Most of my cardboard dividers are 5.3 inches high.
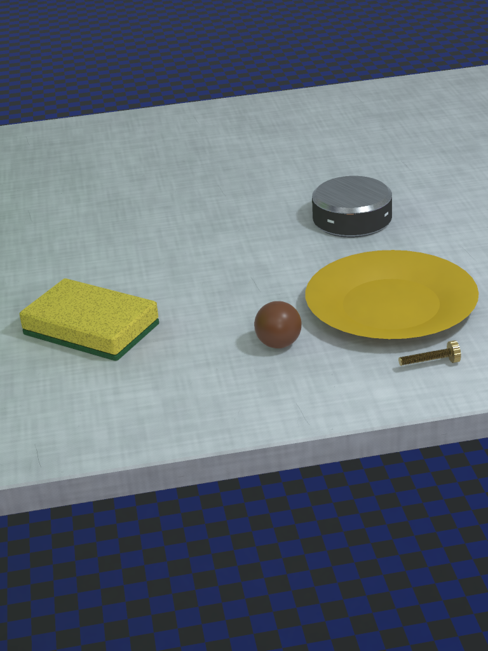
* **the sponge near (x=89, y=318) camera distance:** 42 inches
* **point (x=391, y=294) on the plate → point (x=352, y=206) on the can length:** 5 inches
